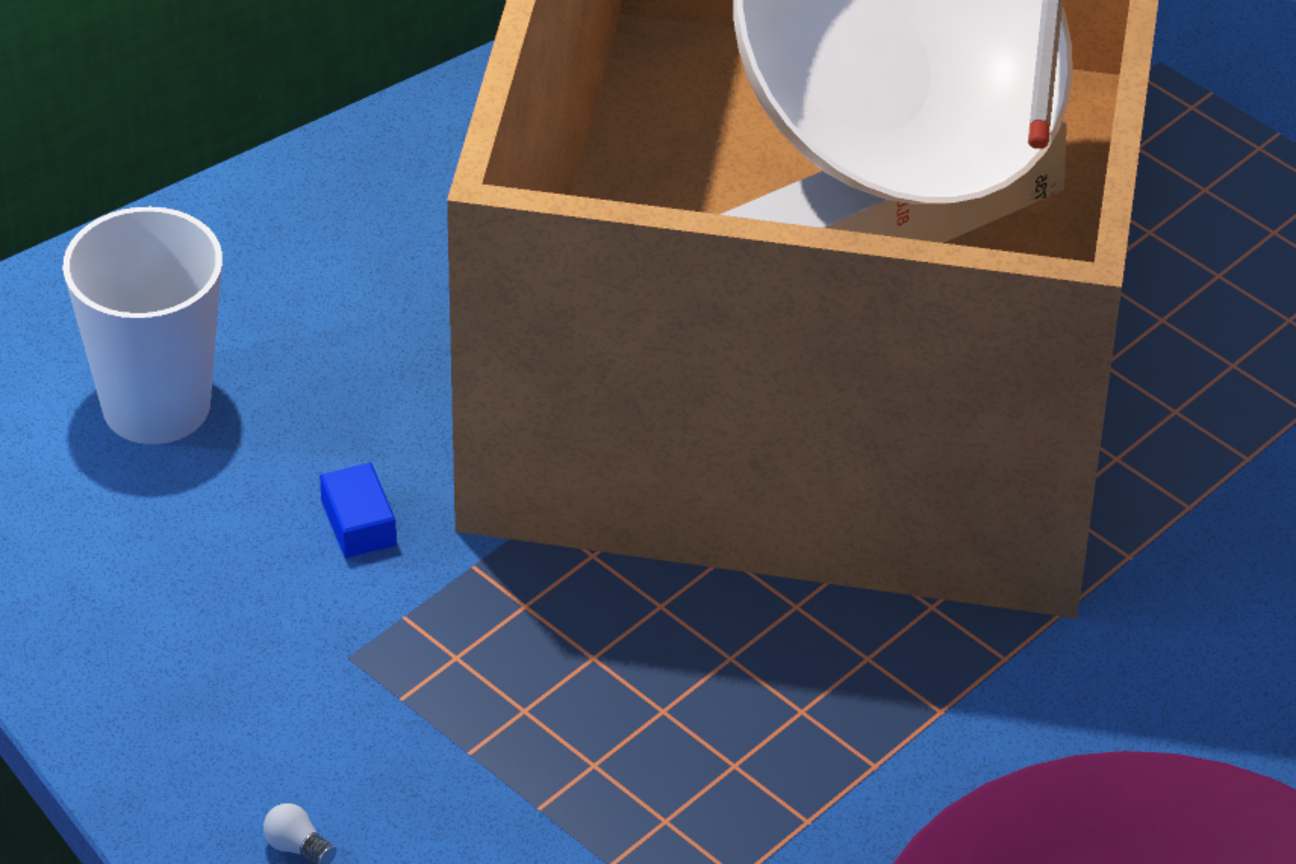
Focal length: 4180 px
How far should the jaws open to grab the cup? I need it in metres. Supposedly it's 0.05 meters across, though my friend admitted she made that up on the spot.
0.07

